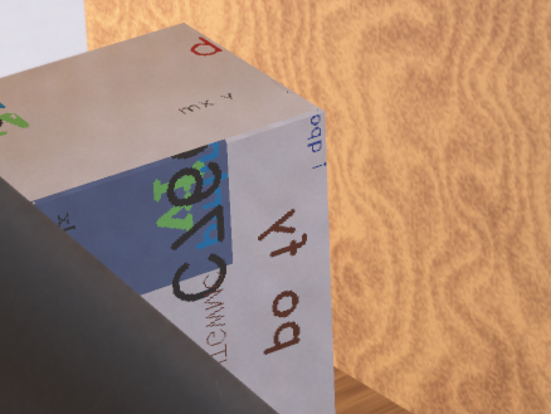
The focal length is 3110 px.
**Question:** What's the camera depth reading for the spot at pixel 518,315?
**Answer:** Approximately 81.5 centimeters.

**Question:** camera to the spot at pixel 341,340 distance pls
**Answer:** Approximately 88.6 centimeters.

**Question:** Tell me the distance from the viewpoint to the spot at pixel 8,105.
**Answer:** Approximately 70.4 centimeters.

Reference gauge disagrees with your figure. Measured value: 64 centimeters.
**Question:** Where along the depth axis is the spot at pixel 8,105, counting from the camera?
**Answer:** 64 centimeters.

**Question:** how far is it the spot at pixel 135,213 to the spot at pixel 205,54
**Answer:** Approximately 5.5 centimeters.

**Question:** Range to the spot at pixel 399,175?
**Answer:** Approximately 76.2 centimeters.

